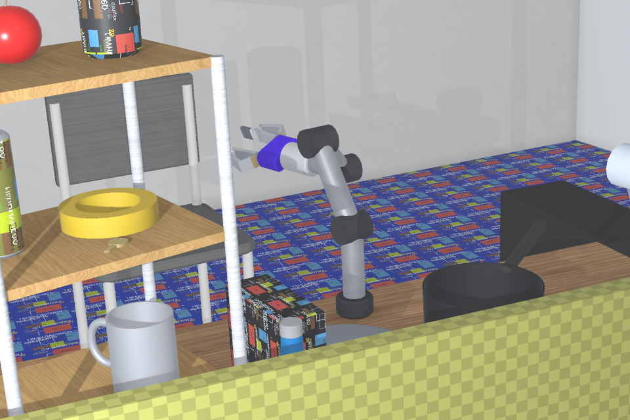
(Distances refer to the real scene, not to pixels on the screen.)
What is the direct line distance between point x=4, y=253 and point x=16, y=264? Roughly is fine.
Estimated: 0.02 m.
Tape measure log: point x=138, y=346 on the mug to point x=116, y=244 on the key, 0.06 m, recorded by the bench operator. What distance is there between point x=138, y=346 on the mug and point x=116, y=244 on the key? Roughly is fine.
It's 0.06 m.
